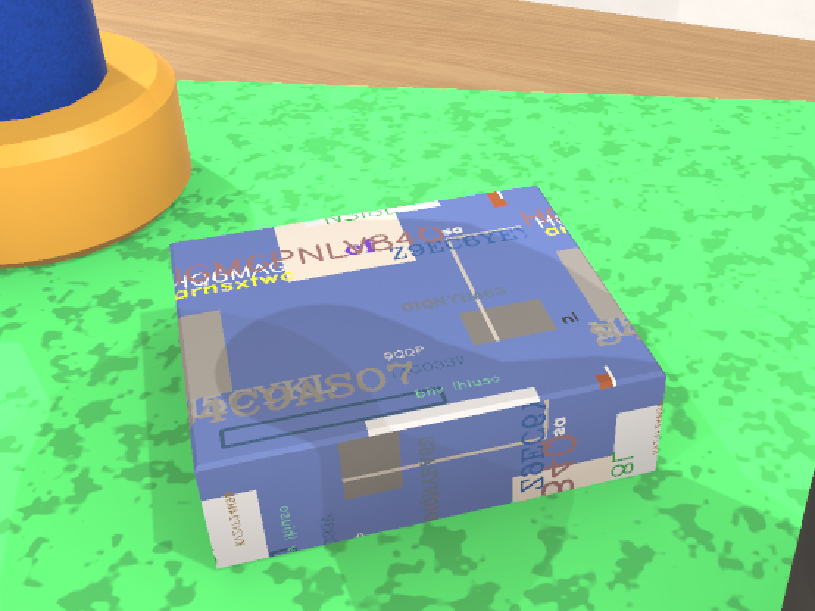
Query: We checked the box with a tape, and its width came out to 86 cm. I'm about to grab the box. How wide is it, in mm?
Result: 86 cm can't be right. It looks like about 86 mm.
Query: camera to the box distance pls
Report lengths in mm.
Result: Approx. 202 mm
